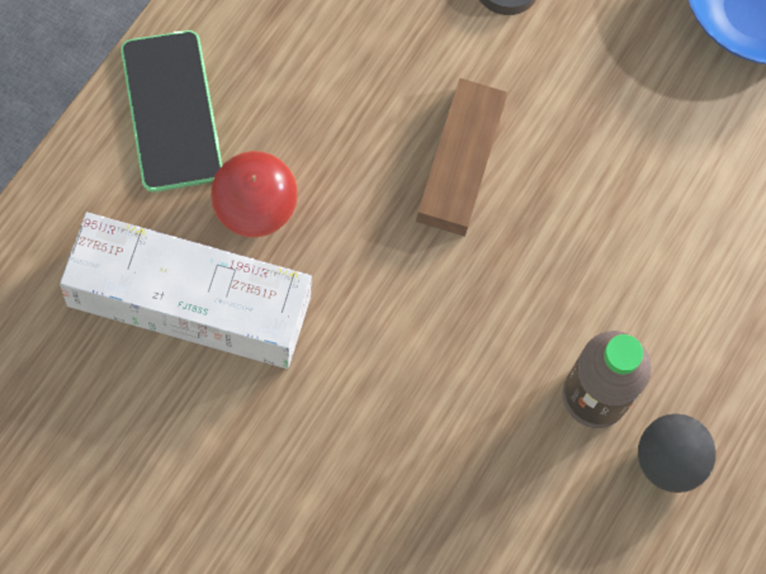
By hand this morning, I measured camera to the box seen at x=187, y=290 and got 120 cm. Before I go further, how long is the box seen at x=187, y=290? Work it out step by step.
Distance: about 120.0 cm (from the question)
Edges: (70, 257), (300, 322)
Size in pixels = sqrt((300 - 70)^2 + (322 - 257)^2) = 239 px
Focal length: about 1870 px
Physical size = distance * size in pixels / focal length = 120.0 * 239 / 1870 = 15.3 cm
